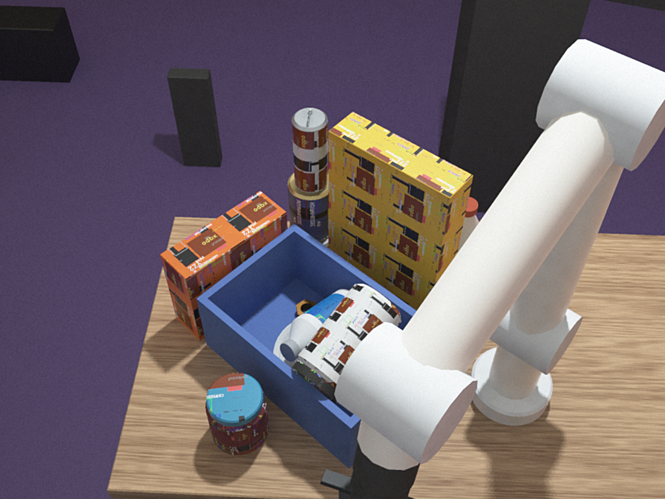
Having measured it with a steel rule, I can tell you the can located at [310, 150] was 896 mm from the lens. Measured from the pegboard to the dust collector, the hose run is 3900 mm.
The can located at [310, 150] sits 896 mm from the camera.
